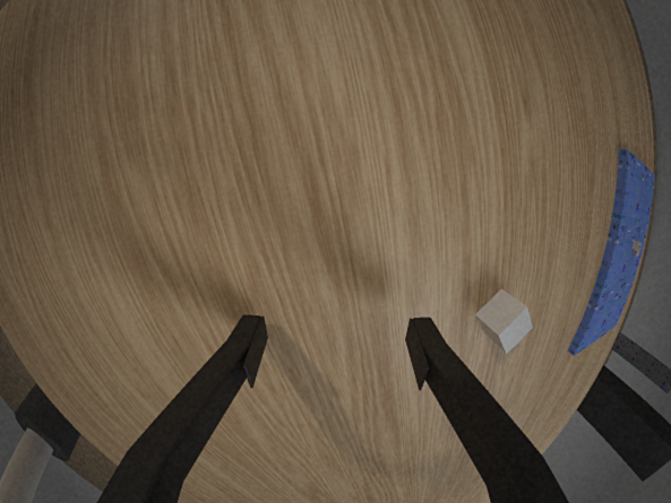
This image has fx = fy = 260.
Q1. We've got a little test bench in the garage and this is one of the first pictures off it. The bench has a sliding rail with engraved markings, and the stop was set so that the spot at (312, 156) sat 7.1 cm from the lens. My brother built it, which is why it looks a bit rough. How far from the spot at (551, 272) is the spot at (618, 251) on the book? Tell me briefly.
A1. 9.2 cm

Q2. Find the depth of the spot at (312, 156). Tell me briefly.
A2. Based on your figure, 7.1 cm.

